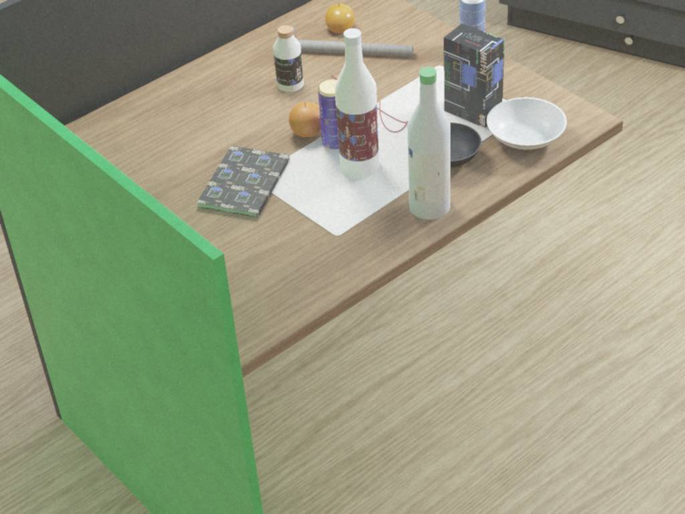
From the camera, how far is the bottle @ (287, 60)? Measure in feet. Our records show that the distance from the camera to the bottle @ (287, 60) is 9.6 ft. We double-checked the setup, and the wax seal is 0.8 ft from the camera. 9.6 ft
